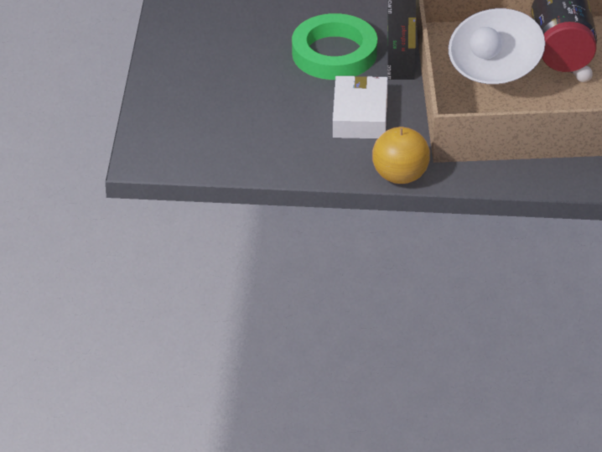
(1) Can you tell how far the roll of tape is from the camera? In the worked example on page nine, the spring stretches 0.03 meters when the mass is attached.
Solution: 4.04 meters.
